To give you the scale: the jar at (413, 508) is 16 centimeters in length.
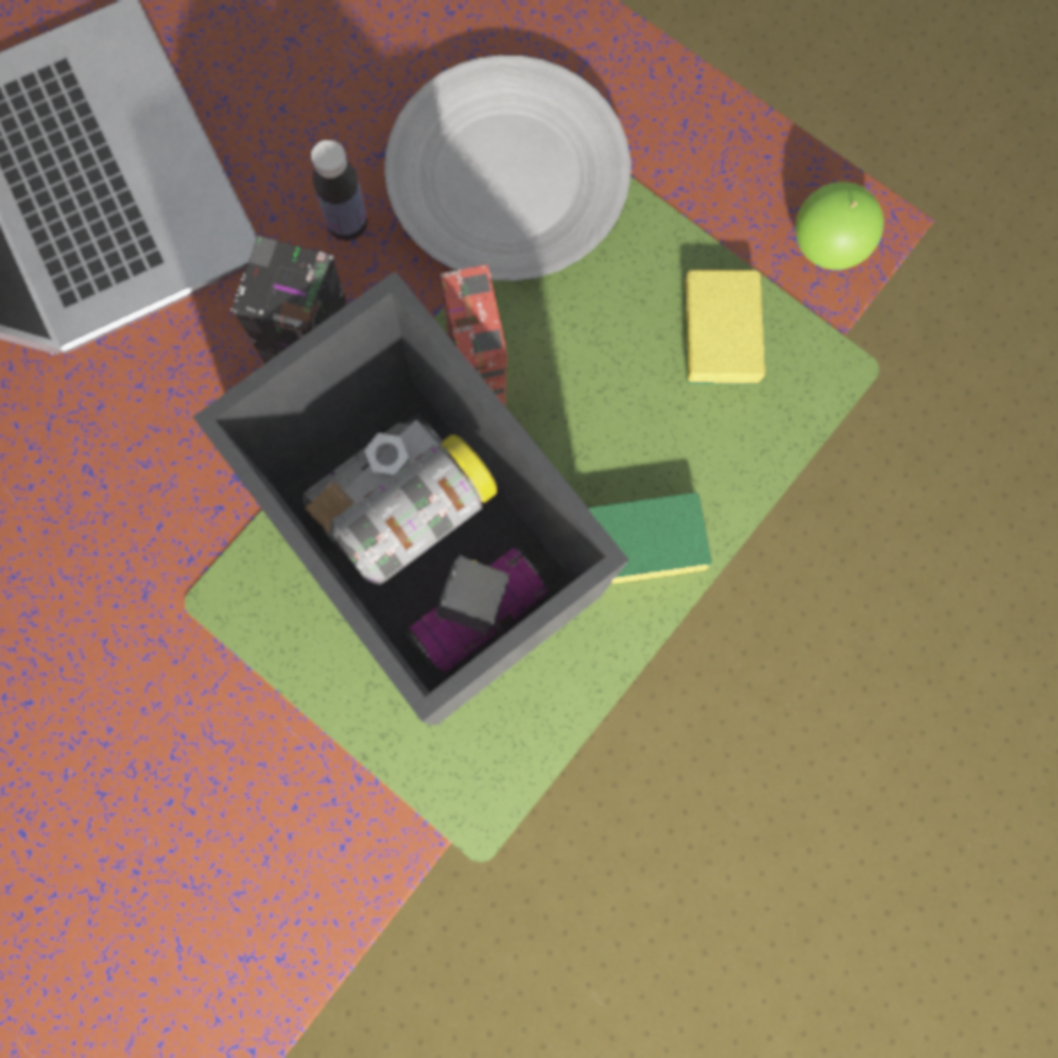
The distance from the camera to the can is 120 centimeters.
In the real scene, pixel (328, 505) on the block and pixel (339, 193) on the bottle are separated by 40 centimeters, point to point.
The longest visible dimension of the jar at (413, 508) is 16 centimeters.
